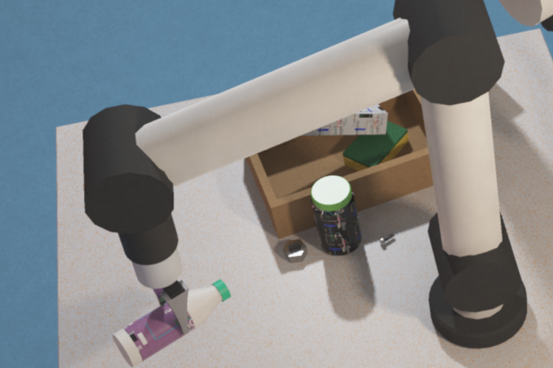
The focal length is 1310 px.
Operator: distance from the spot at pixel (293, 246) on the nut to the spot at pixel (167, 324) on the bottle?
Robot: approx. 0.3 meters
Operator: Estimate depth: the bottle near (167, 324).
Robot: approx. 1.8 meters
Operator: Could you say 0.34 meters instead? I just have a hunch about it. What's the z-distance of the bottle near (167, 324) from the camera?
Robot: approx. 1.8 meters
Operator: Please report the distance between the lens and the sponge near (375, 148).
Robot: approx. 2.1 meters
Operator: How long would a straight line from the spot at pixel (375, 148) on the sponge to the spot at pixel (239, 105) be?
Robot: approx. 0.61 meters
